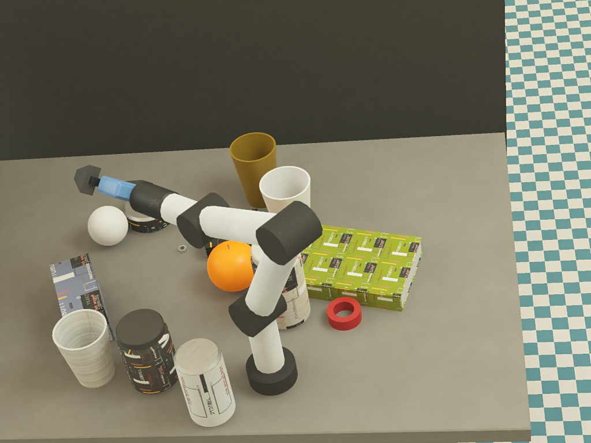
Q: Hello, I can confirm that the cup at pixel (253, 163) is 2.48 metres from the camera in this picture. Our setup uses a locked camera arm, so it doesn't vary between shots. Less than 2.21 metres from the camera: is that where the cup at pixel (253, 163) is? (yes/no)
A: No
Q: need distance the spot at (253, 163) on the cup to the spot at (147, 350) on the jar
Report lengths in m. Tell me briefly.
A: Straight line: 0.53 metres.
